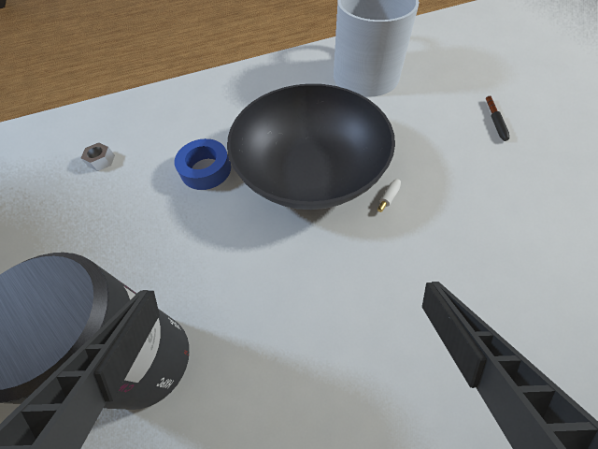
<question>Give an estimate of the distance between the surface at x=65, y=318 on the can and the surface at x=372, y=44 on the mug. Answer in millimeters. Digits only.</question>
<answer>355</answer>
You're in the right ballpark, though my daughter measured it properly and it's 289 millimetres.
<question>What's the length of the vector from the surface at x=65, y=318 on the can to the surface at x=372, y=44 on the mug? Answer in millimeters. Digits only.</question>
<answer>289</answer>
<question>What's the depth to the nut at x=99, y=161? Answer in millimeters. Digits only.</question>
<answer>276</answer>
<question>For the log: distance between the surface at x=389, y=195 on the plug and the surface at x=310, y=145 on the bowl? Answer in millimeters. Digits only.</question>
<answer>85</answer>
